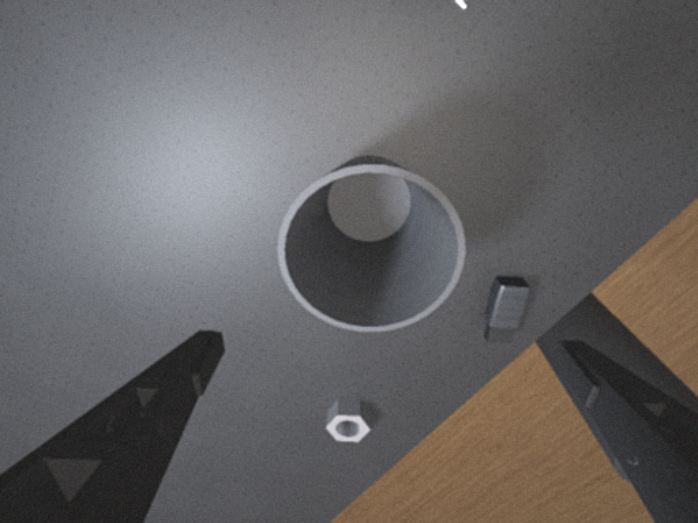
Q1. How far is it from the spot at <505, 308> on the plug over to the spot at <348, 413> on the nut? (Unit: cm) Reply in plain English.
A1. It's about 15 cm.

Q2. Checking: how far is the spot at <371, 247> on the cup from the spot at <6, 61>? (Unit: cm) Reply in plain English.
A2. About 22.5 cm apart.

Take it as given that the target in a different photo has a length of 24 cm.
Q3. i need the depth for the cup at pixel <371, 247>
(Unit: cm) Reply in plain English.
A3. 22.4 cm or so.

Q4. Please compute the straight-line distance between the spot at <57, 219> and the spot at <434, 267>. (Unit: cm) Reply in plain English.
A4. roughly 24.4 cm

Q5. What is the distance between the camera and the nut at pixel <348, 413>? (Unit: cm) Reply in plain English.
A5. It's roughly 29.1 cm from the lens.

